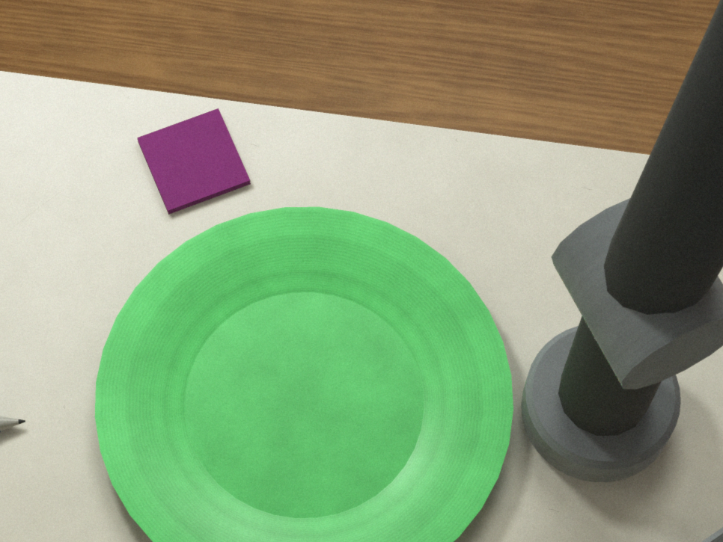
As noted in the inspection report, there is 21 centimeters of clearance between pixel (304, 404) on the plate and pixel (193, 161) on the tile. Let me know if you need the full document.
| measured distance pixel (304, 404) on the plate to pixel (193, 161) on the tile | 21 centimeters |
